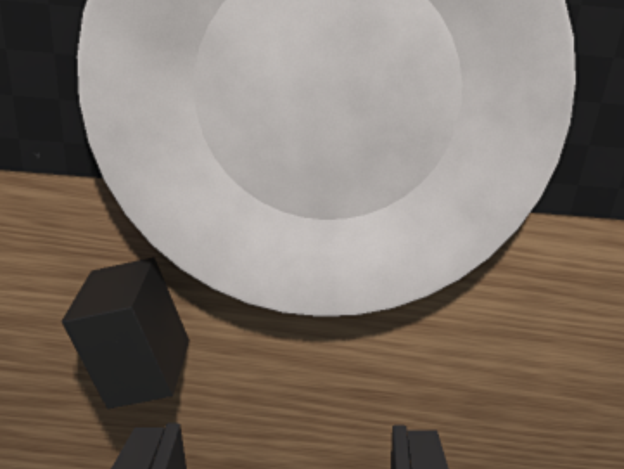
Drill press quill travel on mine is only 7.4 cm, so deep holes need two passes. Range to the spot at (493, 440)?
about 46.4 cm
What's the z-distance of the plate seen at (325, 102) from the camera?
about 35.4 cm
